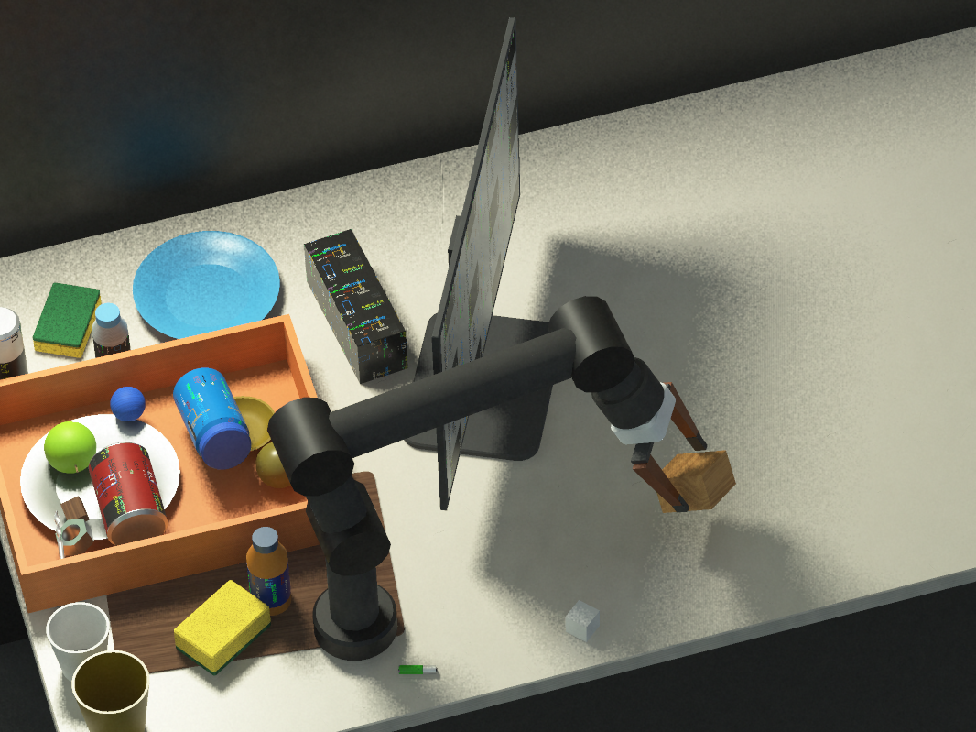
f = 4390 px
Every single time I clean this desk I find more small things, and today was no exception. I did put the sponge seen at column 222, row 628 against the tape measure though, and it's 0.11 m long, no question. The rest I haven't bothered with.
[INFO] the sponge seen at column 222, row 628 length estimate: 0.11 m
